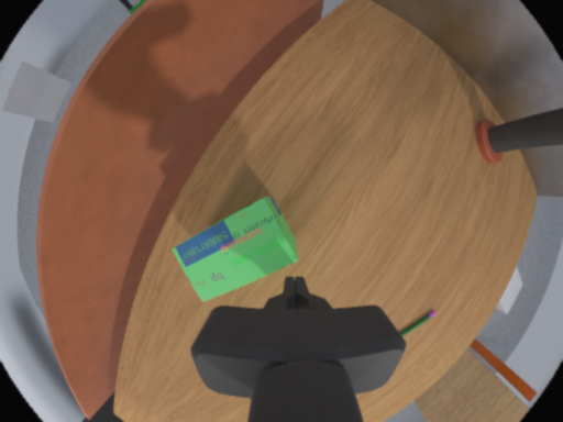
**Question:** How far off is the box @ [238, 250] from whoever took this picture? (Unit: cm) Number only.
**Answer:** 17

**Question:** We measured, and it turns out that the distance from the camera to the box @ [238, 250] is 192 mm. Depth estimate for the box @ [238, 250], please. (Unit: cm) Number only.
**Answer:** 19.2

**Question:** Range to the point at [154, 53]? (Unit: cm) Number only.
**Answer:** 15.3

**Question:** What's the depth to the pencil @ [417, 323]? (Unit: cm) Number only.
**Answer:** 27.7

